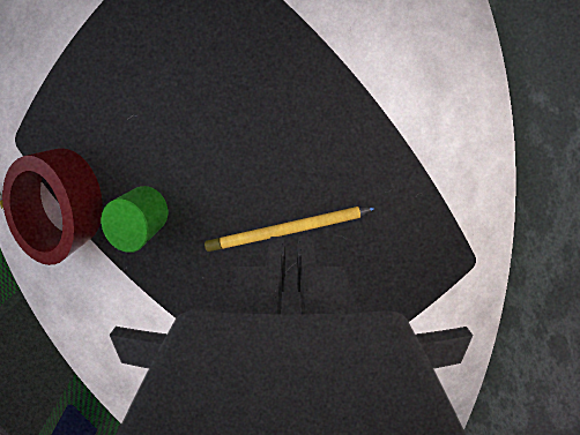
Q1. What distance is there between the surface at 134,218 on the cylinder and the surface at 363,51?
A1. Roughly 8.8 in in a straight line.

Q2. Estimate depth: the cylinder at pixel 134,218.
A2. The camera is 7.5 in from the cylinder at pixel 134,218.

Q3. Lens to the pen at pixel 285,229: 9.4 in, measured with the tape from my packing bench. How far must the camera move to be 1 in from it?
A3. Going by the figure you gave, it's 8.4 in.

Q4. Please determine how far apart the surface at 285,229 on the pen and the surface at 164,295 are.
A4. 5.8 in

